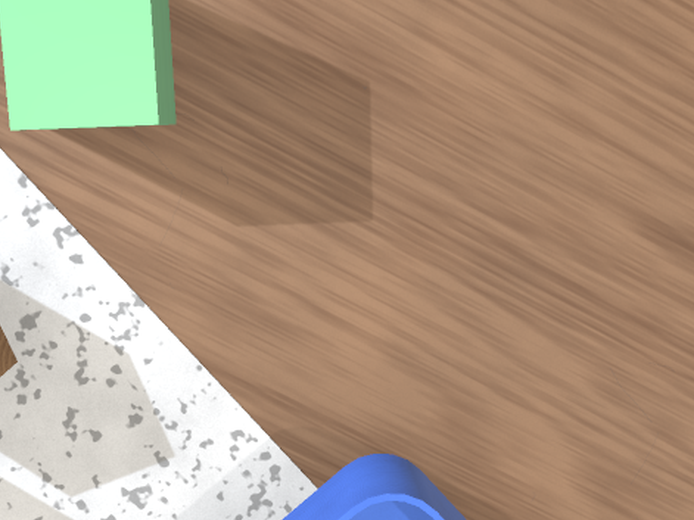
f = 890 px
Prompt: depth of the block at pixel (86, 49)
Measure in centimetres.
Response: 28.9 centimeters

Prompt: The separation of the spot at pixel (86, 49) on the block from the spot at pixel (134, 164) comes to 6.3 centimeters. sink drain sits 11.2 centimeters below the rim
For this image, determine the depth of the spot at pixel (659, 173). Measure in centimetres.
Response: 35.6 centimeters

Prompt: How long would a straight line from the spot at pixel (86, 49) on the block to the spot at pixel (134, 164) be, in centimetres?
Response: 6.3 centimeters

